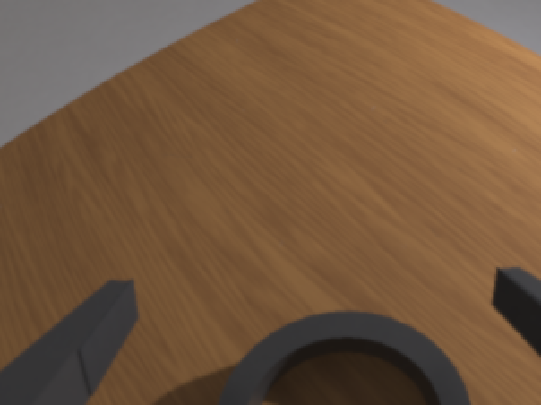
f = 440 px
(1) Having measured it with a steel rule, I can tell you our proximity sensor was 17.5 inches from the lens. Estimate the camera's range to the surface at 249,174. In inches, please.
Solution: 10.2
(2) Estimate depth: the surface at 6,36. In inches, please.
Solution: 77.6
